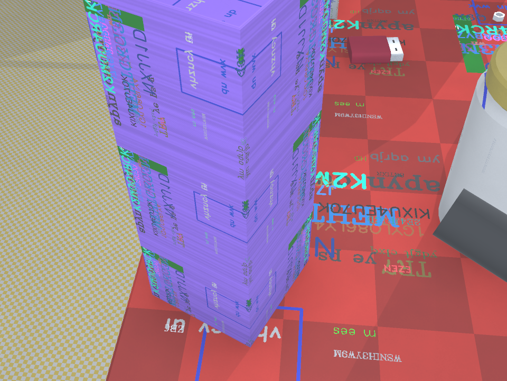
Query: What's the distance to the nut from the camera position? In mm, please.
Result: 583 millimetres
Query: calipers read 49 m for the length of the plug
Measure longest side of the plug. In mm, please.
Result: 49 m can't be right. It looks like about 49 millimetres.
